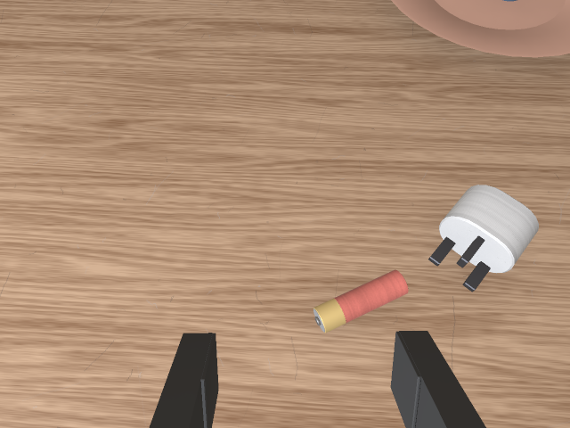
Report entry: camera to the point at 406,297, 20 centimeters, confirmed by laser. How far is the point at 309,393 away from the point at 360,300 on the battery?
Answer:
Approx. 4.5 centimeters.
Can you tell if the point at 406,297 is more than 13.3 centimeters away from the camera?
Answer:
Yes.
